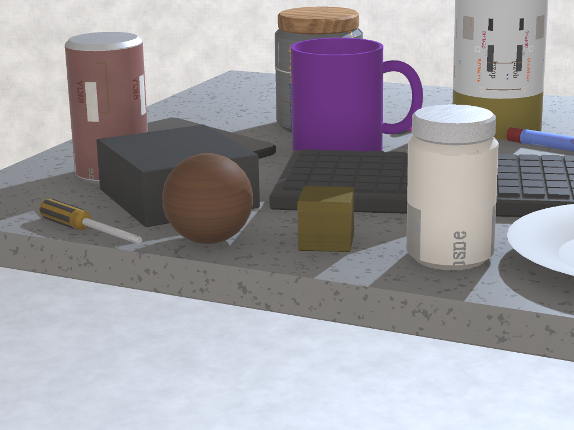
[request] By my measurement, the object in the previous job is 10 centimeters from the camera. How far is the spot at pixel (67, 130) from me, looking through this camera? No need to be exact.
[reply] Approx. 359 centimeters.
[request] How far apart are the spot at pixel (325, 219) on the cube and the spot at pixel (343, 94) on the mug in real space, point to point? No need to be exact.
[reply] Approx. 23 centimeters.
